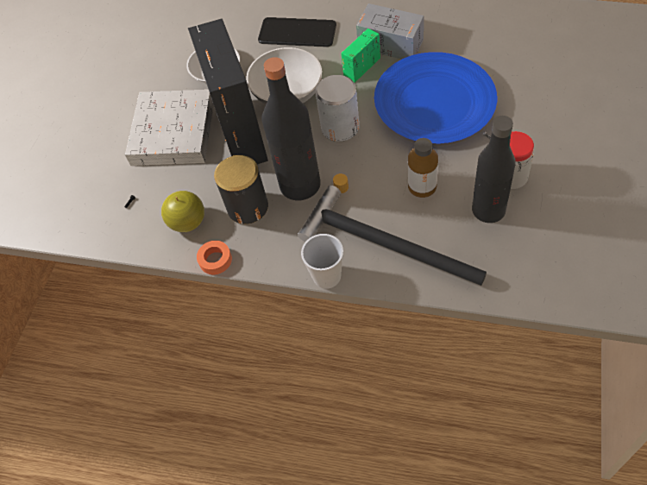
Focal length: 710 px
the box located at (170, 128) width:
0.15 m
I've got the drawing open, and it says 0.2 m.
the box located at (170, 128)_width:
0.2 m
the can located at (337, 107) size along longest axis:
0.17 m
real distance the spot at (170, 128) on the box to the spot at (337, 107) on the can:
0.44 m
